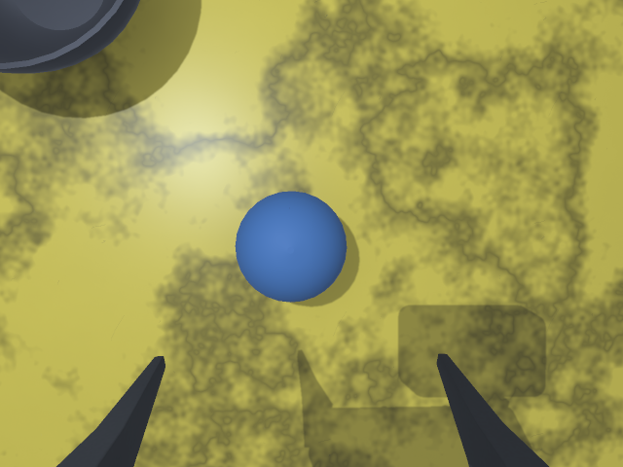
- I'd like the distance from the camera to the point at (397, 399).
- 29 cm
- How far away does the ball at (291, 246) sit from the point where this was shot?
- 21 cm
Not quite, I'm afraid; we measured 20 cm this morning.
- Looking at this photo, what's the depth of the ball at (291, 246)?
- 20 cm
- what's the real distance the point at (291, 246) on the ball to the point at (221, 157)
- 9 cm
